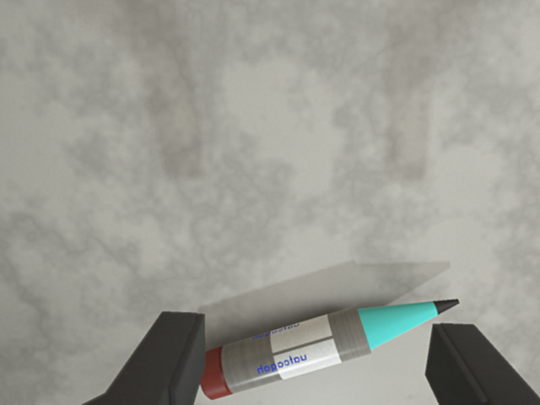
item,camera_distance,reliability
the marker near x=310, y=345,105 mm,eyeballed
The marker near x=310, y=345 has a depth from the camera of 129 mm.
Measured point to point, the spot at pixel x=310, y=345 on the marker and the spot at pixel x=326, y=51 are 87 mm apart.
